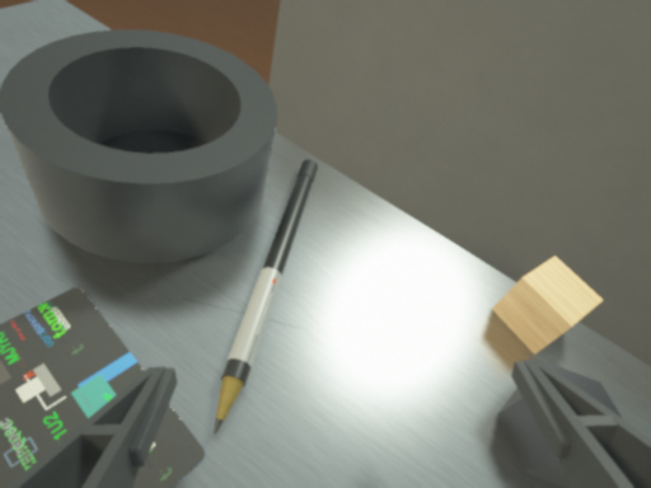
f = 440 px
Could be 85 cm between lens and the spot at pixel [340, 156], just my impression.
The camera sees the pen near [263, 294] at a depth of 18 cm.
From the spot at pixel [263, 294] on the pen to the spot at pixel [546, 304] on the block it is 12 cm.
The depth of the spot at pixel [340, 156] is 64 cm.
